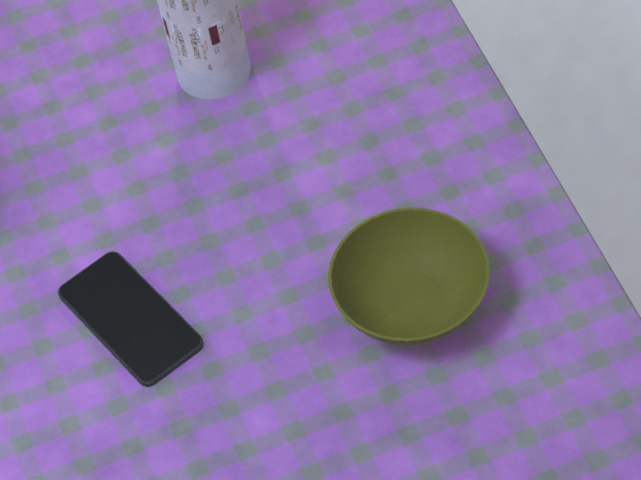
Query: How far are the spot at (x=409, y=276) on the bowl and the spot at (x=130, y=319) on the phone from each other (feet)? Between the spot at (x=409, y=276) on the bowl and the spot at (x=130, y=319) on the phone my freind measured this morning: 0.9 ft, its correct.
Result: 0.9 ft
